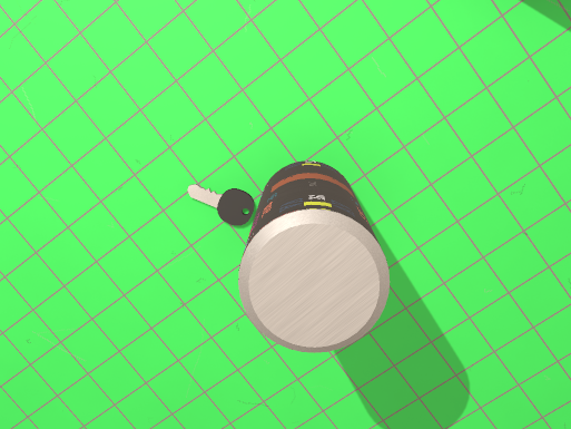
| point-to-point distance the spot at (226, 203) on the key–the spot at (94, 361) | 0.131 m |
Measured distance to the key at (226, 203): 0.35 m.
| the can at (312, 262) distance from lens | 0.214 m |
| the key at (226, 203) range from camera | 0.35 m |
